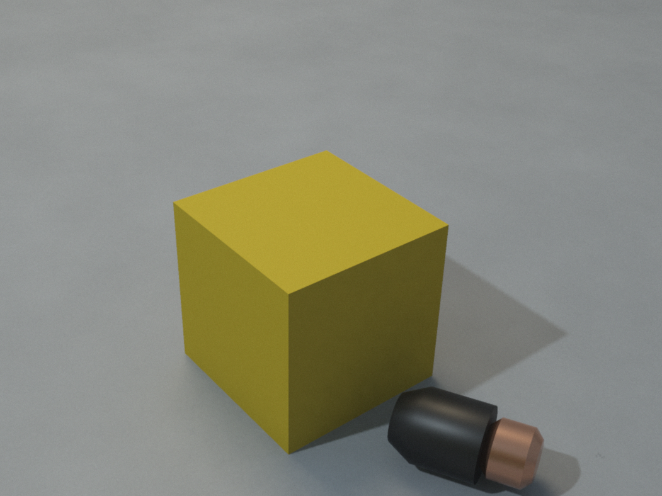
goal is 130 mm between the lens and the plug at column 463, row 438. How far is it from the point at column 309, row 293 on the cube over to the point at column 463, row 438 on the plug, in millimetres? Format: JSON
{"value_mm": 54}

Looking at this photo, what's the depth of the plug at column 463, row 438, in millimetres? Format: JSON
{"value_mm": 237}

